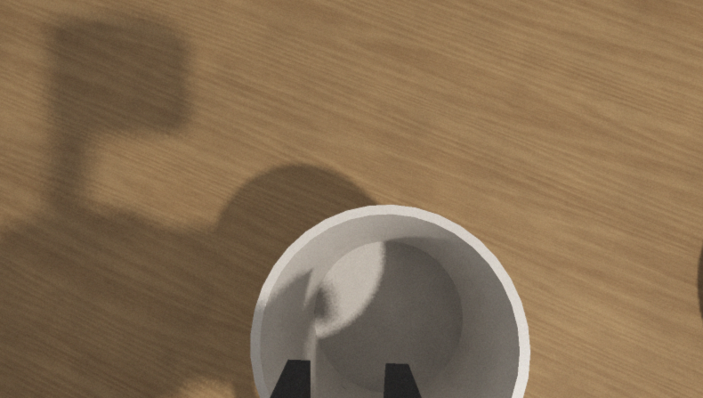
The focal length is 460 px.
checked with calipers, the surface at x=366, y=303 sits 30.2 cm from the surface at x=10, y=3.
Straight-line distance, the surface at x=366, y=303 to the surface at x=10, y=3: 30.2 cm.
